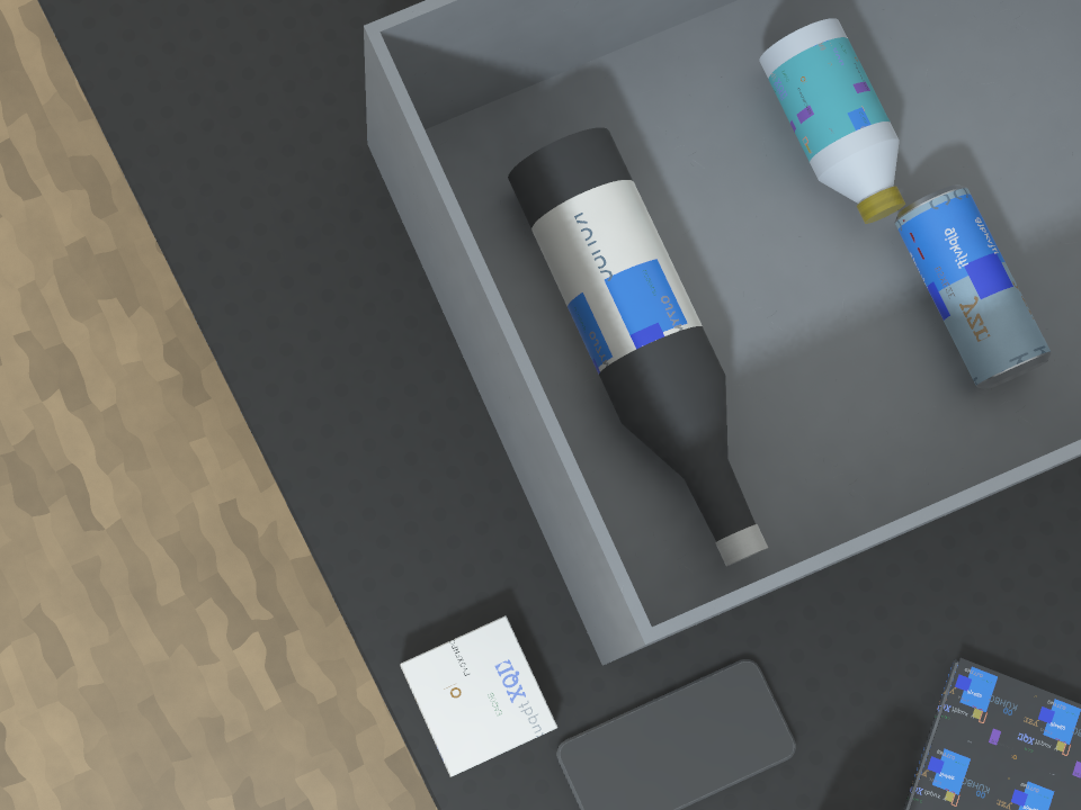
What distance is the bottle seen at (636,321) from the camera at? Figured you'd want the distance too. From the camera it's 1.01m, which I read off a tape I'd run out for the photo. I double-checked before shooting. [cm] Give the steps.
Distance = 101.0 cm (from the question)
So the depth is 101.0 cm.
